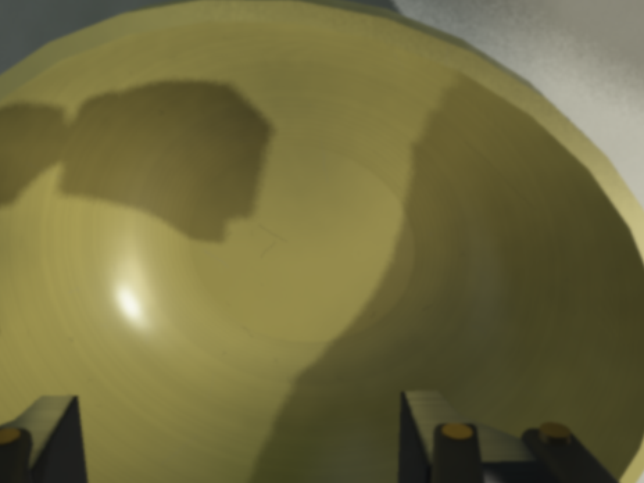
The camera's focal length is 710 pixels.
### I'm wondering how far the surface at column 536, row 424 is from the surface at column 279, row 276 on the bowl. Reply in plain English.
approx 2.8 inches

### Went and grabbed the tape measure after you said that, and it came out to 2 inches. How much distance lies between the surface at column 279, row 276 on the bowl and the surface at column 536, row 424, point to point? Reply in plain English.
According to the information above, 2 inches.

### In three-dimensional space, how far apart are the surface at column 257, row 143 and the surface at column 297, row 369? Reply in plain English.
I get 1.9 inches.

